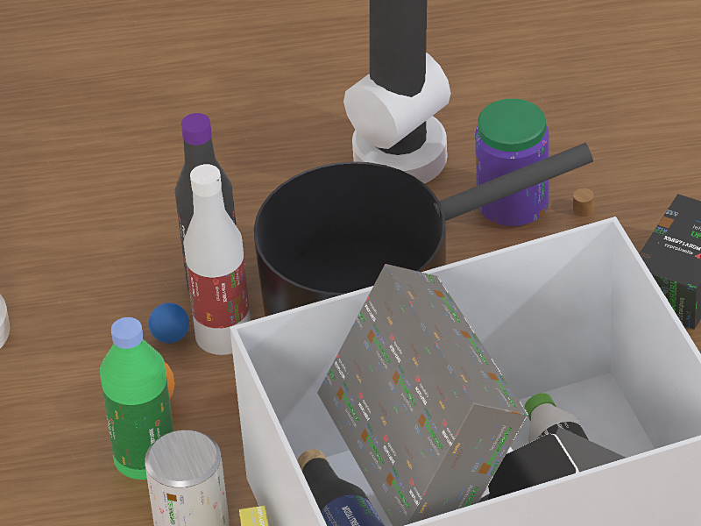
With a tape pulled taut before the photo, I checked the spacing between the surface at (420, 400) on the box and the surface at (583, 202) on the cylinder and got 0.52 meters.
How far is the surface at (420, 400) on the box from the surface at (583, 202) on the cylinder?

0.52 meters

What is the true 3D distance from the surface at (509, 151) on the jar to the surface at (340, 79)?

Roughly 0.31 meters

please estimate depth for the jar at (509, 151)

Roughly 2.84 meters

